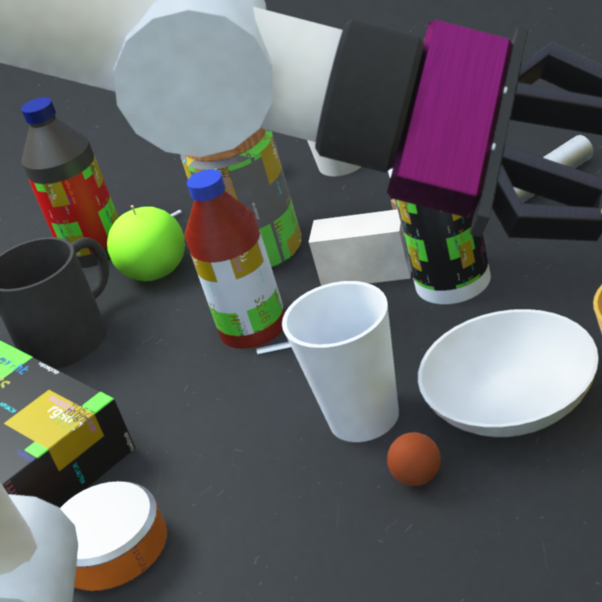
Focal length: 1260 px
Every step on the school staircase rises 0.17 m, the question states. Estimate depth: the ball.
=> About 0.928 m
